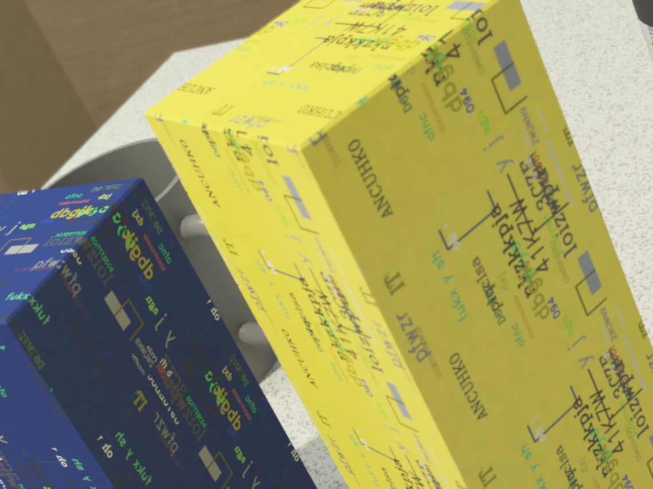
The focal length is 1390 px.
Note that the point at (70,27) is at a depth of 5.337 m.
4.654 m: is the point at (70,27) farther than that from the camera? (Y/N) Y
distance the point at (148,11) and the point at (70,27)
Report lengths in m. 0.416 m
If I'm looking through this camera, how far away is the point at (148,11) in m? 5.087 m
